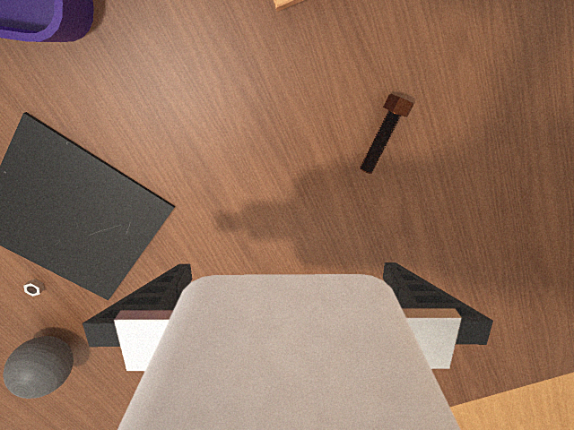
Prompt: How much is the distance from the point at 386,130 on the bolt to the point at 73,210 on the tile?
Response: 7.3 inches.

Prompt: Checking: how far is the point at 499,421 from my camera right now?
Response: 57.6 inches.

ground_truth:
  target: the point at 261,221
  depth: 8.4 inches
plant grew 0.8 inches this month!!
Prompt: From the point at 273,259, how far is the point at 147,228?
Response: 3.2 inches.

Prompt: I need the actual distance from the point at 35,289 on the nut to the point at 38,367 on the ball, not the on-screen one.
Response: 2 inches.

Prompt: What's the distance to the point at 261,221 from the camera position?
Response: 8.4 inches.

